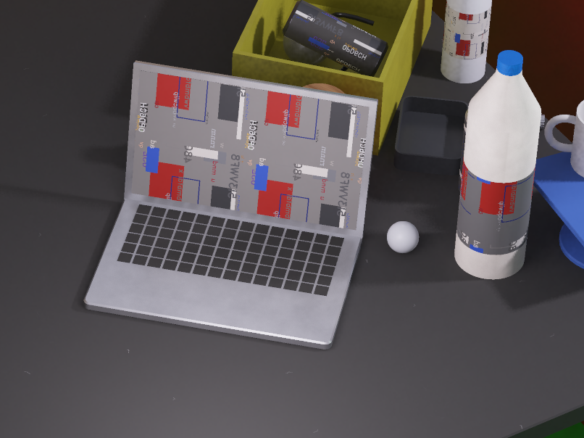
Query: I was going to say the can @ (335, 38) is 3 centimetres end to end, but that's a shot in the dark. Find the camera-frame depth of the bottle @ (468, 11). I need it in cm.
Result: 388 centimetres
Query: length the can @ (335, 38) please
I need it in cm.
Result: 13 centimetres
